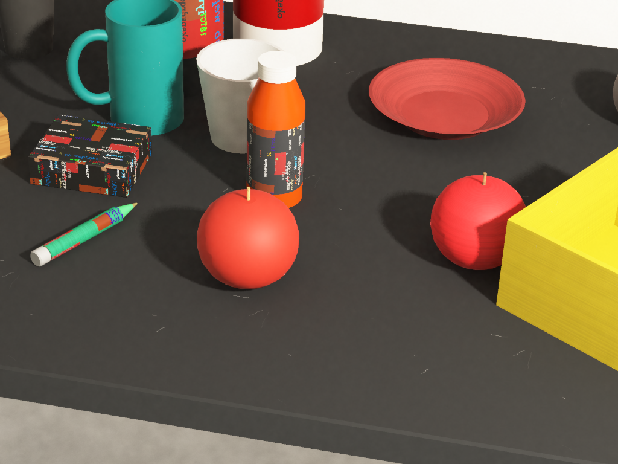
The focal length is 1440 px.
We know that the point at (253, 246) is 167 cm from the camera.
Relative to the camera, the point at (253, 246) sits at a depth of 167 cm.
